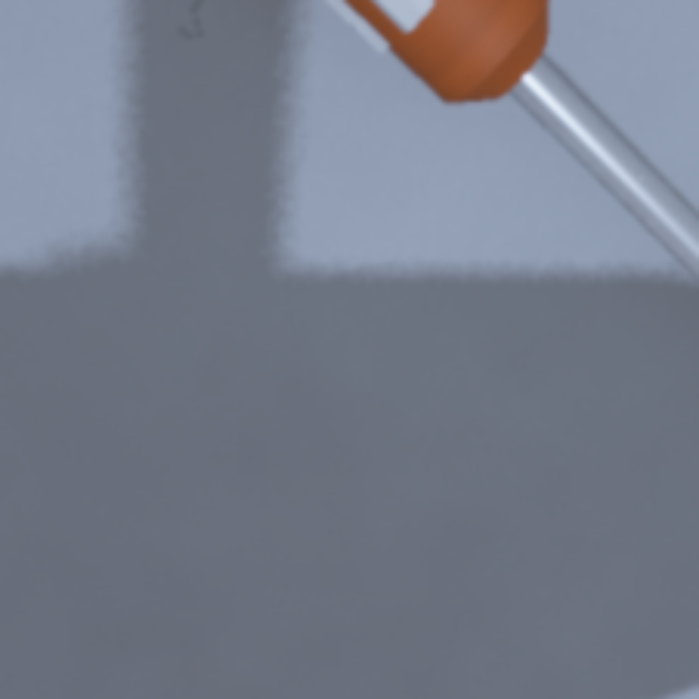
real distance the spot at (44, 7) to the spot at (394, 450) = 56 mm
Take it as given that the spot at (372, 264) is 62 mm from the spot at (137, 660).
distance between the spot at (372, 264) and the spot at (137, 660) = 62 mm
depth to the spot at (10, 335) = 115 mm
